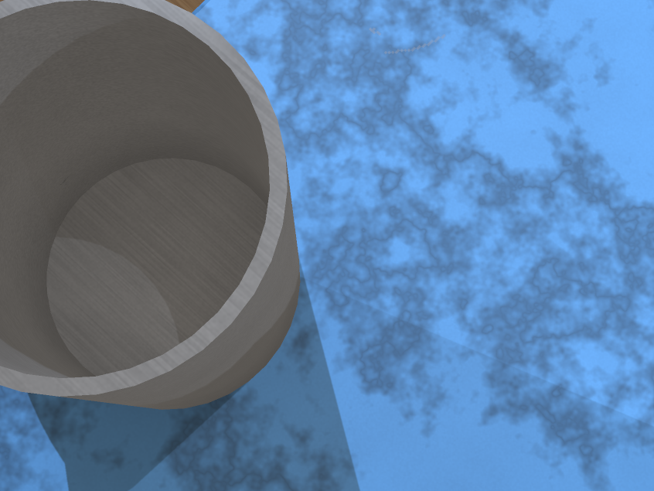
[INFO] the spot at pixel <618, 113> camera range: 28.8 centimetres.
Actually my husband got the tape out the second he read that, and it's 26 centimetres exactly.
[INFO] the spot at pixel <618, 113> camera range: 26 centimetres.
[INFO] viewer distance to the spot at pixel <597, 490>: 24.3 centimetres.
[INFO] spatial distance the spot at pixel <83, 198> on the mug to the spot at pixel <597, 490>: 14.6 centimetres.
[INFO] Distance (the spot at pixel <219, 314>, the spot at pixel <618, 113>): 14.9 centimetres.
